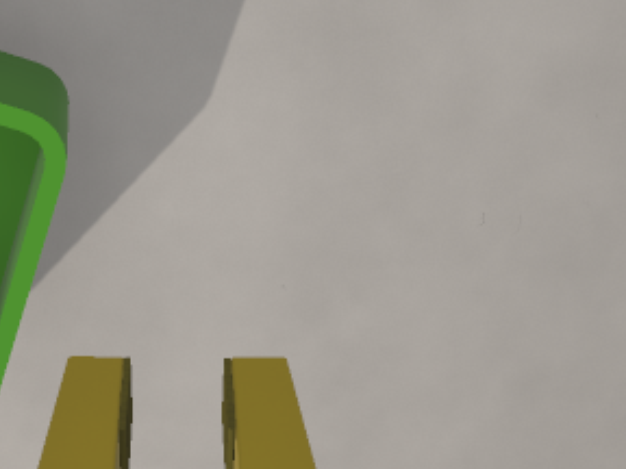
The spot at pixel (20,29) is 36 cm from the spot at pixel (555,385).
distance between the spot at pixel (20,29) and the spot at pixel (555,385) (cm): 36
